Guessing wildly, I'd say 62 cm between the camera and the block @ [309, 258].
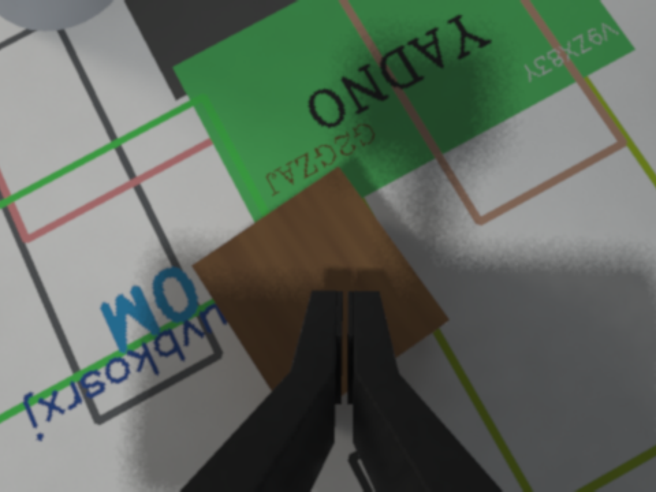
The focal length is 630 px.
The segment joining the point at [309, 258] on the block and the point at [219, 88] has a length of 7.9 cm.
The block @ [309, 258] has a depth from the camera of 14.1 cm.
